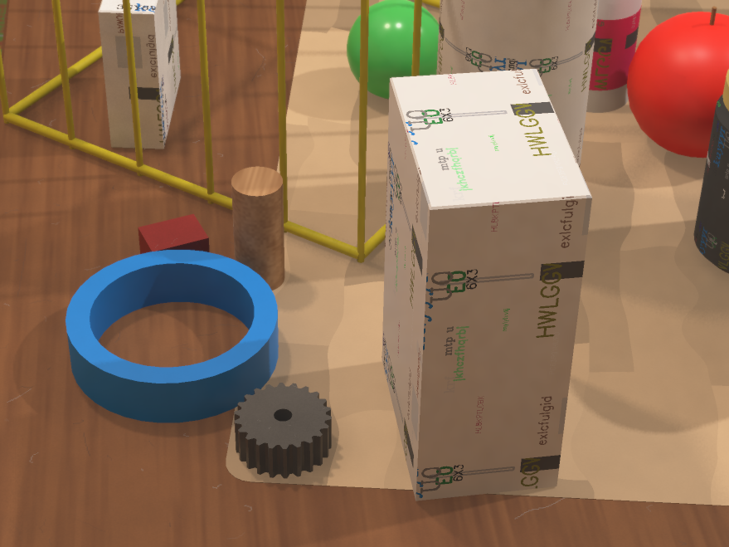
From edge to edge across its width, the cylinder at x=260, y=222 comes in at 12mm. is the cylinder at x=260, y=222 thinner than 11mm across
no

